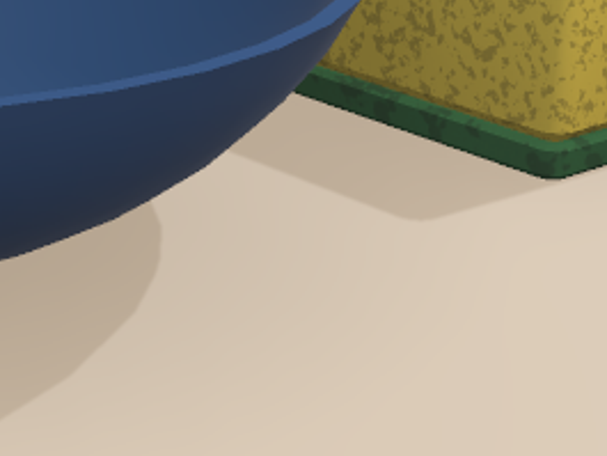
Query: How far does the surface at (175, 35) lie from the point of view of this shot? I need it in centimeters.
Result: Depth: 35.3 centimetres.
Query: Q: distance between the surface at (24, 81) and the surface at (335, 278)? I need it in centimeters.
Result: My estimate is 8.2 centimetres.
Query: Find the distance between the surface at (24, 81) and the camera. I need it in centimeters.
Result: Roughly 36.1 centimetres from the viewpoint.
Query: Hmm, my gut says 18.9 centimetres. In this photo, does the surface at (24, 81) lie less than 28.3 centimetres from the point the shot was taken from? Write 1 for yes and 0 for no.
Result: 0
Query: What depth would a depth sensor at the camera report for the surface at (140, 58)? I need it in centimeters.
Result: Roughly 35.4 centimetres from the viewpoint.
